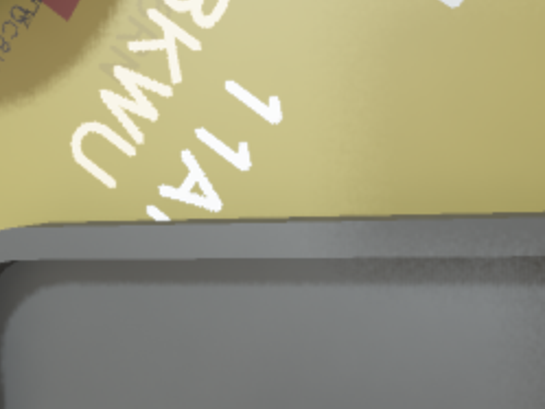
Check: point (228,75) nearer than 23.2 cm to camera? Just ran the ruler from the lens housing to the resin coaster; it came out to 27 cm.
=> Yes
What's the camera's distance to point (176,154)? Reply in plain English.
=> About 16.1 cm from the camera.
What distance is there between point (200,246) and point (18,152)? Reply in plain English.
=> I'd say 5.2 cm.
